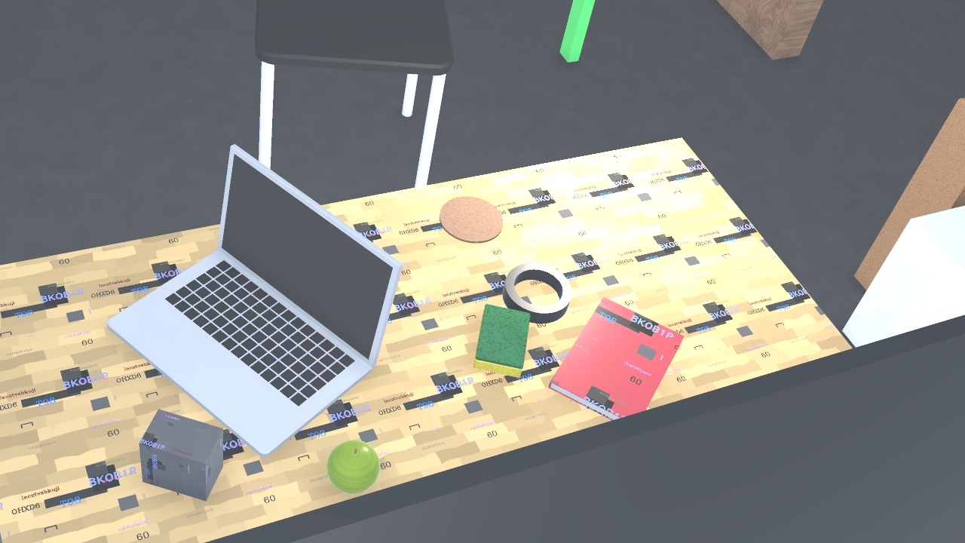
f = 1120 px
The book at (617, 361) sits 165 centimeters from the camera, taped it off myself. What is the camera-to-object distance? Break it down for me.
Distance = 165.0 cm, as given
So the depth is 165.0 cm.
